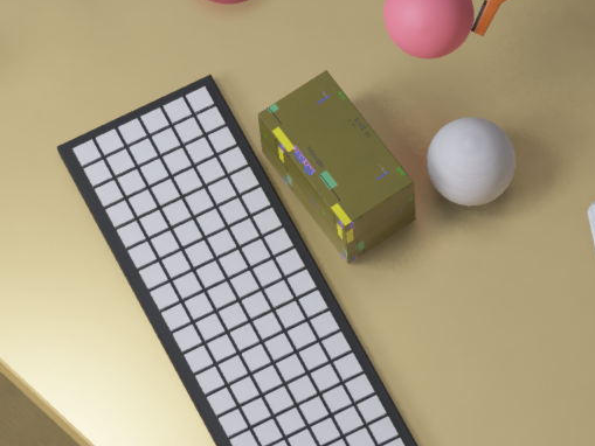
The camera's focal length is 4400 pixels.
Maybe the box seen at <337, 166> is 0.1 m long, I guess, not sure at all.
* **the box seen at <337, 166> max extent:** 0.13 m
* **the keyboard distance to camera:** 3.27 m
